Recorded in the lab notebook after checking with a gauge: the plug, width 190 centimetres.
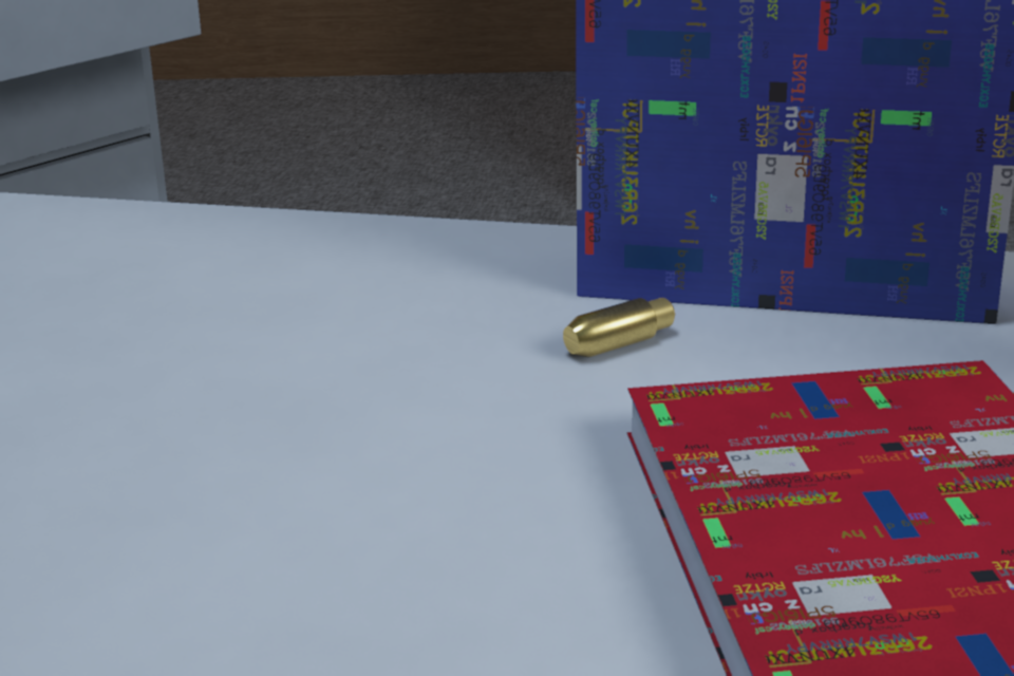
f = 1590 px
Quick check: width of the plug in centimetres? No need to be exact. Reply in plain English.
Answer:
I think there's been a mix-up: it looks like 2 centimetres, not 190 centimetres.
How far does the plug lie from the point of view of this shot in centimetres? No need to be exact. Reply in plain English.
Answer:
I'd estimate 70 centimetres.
